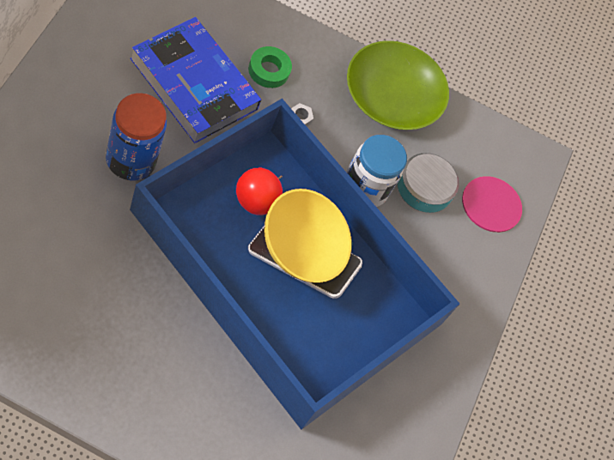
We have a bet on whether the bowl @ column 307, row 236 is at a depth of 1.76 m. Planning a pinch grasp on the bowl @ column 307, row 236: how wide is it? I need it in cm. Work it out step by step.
Distance from the camera ≈ 161.9 cm
Edge pixels: (265, 235), (349, 235)
Size in the image = 349 − 265 = 84 px
Focal length ≈ 1200 px
Physical size = distance from the camera × size in the image / focal length = 161.9 × 84 / 1200 = 11.3 cm
